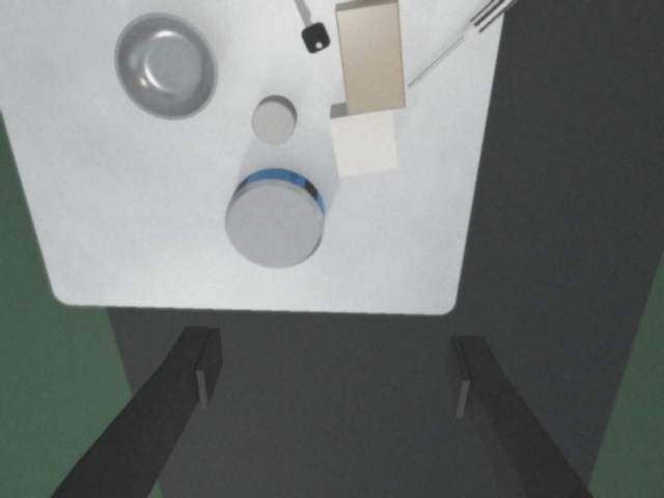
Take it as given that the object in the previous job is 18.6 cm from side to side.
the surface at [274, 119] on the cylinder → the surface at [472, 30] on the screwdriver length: 16.1 cm.
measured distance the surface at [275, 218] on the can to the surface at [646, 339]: 123.9 cm.
